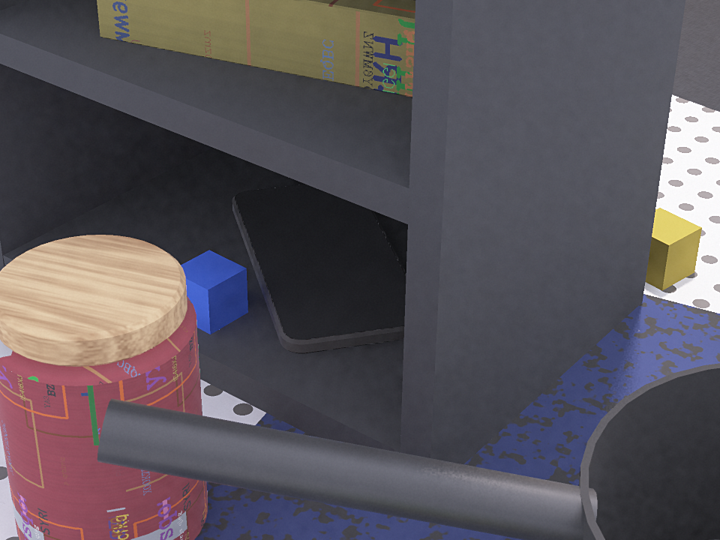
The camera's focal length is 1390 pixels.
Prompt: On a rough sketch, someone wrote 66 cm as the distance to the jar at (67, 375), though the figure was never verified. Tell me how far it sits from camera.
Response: 51.9 cm

